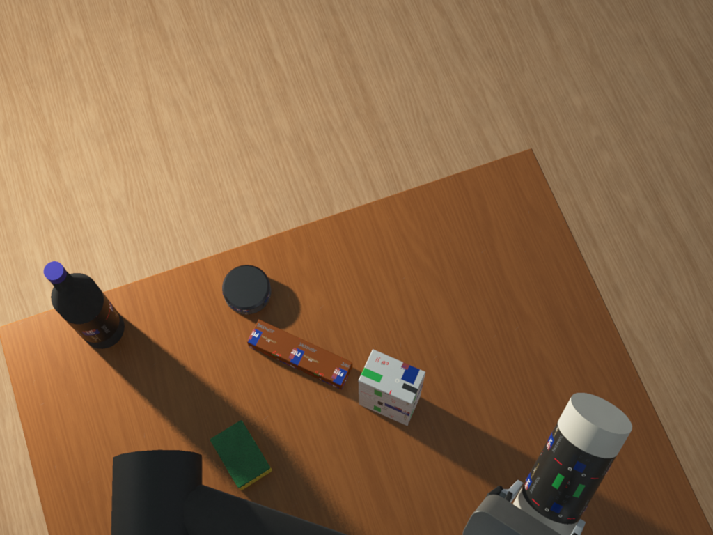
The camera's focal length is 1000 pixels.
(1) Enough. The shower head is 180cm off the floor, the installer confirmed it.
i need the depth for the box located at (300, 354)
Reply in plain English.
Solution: It's 172.1cm away.
